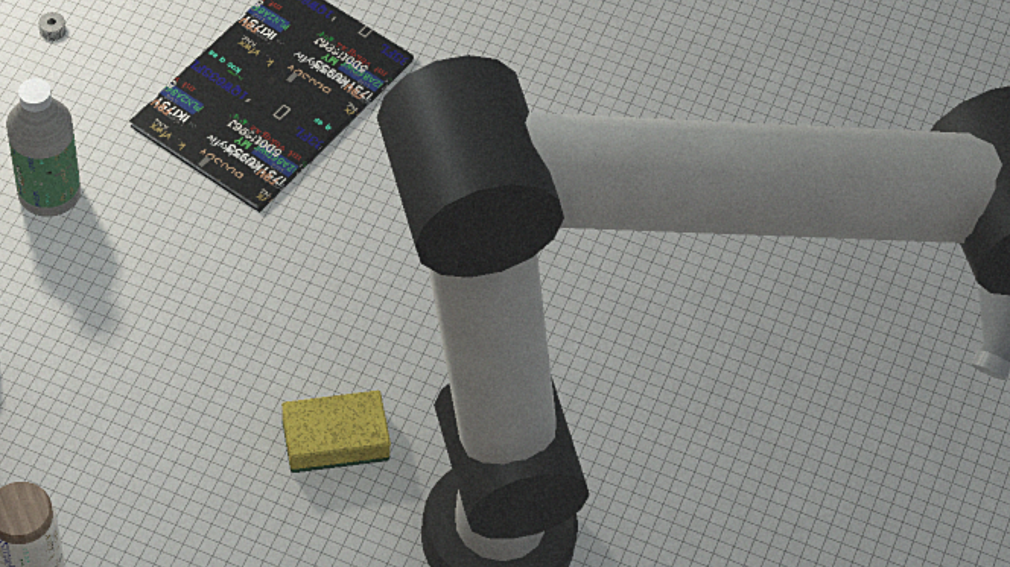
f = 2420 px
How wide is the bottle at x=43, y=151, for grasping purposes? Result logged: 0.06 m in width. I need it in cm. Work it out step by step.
Real size ≈ 6.0 cm (your figure)
There's nothing to calculate: the width is 6.0 cm.
